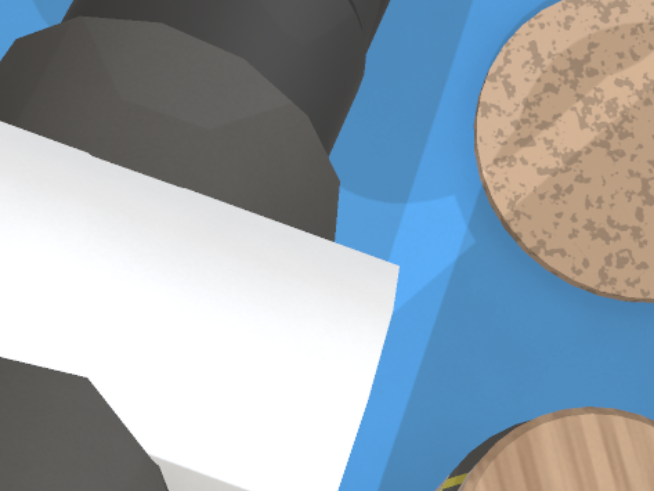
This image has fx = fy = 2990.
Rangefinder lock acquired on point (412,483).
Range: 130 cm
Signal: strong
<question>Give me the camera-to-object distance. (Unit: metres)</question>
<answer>1.3 meters.</answer>
